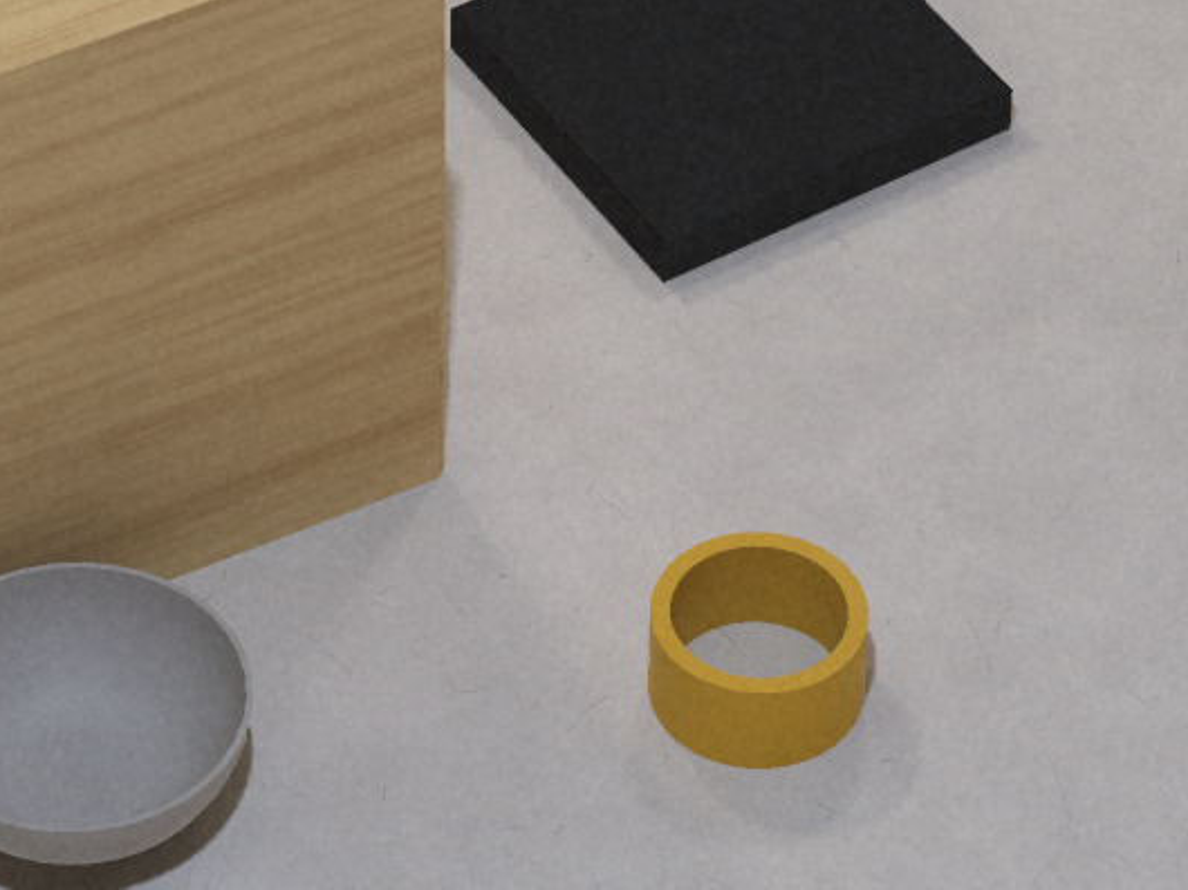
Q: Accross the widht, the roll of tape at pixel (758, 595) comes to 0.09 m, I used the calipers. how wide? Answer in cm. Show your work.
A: True span: about 9.0 cm (your figure)
Answer: 9.0 cm
